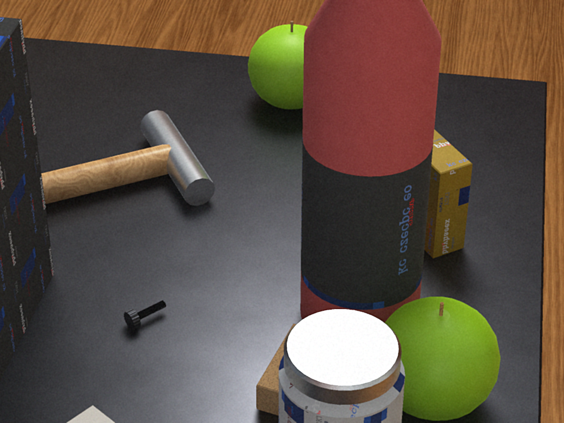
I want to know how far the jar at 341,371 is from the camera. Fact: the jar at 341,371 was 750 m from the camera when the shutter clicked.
About 749 mm, going by the photo. Is 750 m a typo?
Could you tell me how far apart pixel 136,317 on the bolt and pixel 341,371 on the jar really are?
about 280 mm
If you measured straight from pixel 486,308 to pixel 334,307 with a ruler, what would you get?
about 128 mm
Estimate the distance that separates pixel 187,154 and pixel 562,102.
about 1374 mm
